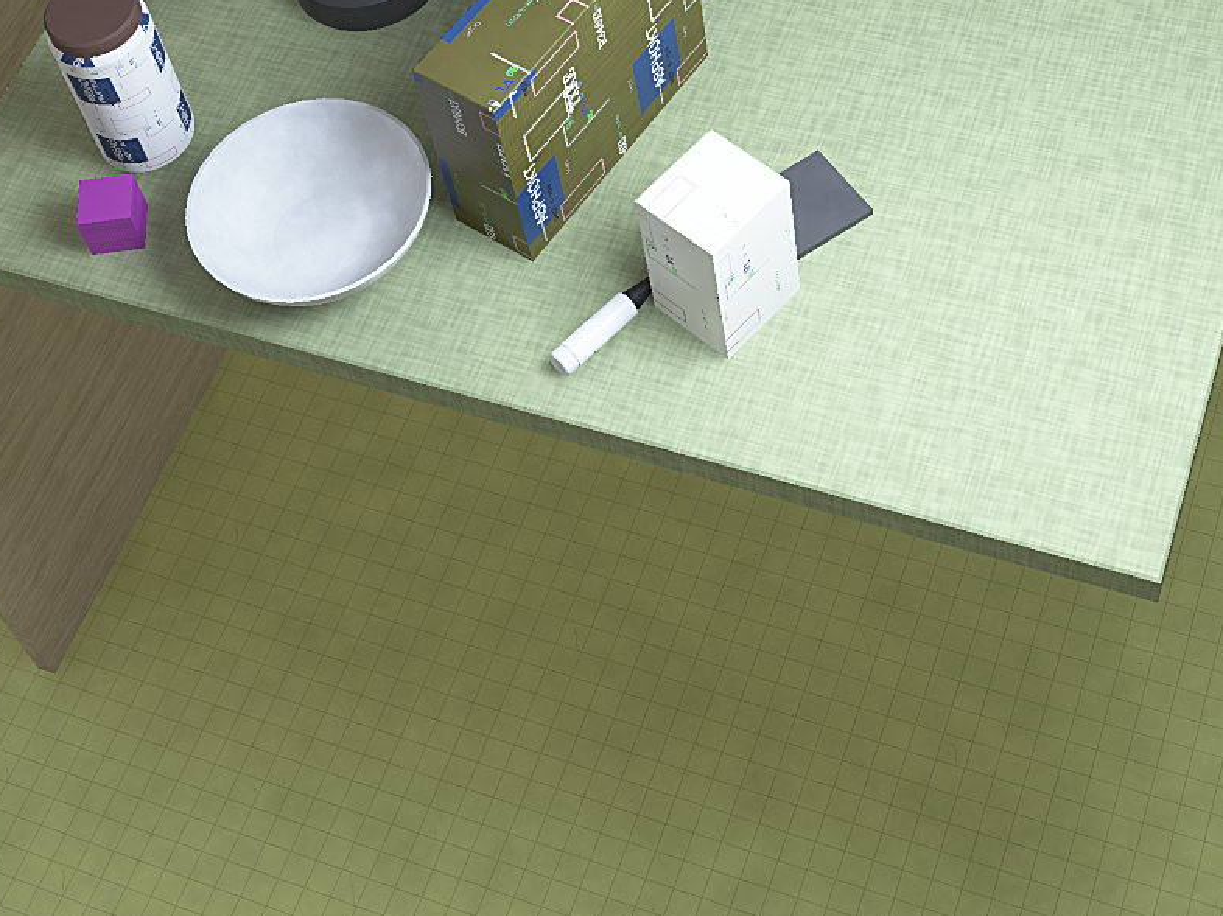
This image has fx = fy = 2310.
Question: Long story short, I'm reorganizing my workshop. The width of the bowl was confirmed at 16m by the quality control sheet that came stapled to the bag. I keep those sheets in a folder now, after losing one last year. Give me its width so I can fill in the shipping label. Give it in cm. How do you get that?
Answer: 16m can't be right, so I'll go by the picture.
Distance ~ 158.7 cm
Opposite edges: (187, 202), (428, 202)
Size in the image = 428 - 187 = 241 px
True size = distance * size in the image / focal length = 158.7 * 241 / 2310 = 16.6 cm
